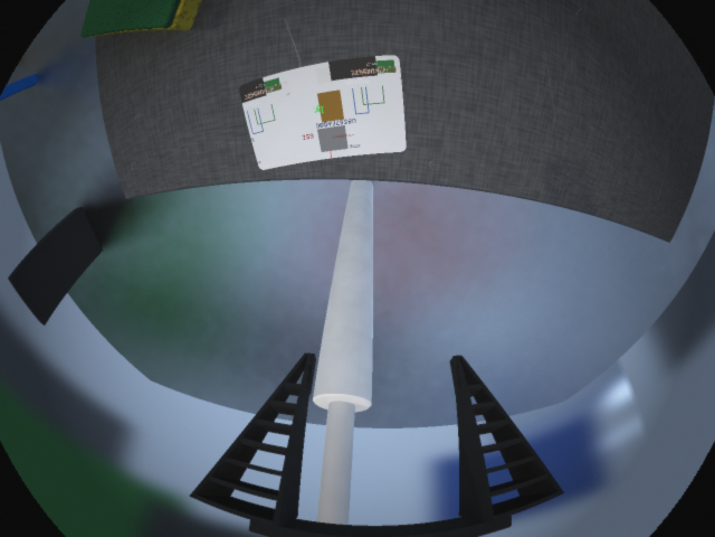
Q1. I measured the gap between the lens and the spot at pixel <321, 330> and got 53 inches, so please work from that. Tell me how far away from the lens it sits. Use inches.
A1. 53

